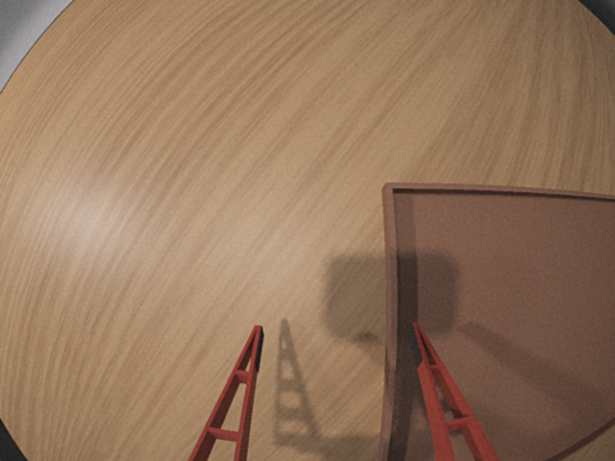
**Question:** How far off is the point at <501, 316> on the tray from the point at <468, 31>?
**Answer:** 23 cm

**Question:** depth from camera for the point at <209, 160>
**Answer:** 16.1 cm

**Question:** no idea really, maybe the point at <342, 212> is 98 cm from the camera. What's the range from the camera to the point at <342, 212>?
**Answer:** 15 cm

